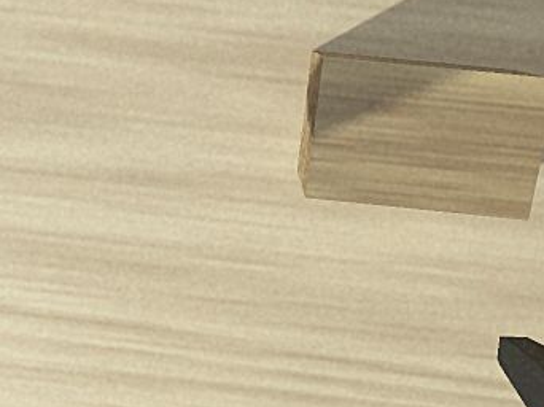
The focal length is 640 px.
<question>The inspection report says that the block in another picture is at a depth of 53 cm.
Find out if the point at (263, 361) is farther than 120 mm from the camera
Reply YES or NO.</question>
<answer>YES</answer>
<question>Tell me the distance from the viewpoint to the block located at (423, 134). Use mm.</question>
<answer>The block located at (423, 134) sits about 137 mm away.</answer>
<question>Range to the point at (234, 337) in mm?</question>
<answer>Estimated at 179 mm.</answer>
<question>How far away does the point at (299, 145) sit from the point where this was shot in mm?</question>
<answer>It's roughly 164 mm from the lens.</answer>
